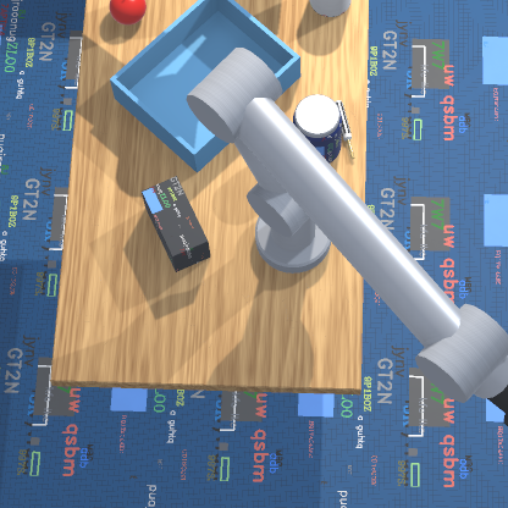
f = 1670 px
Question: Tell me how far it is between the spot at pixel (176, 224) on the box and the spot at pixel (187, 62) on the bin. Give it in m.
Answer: Roughly 0.34 m

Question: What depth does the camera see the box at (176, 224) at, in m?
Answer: Roughly 2.72 m

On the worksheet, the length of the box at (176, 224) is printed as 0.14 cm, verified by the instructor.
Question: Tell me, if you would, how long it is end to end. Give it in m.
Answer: I think there's been a mix-up: it looks like 0.14 m, not 0.14 cm.

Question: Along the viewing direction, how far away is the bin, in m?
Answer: Roughly 2.91 m

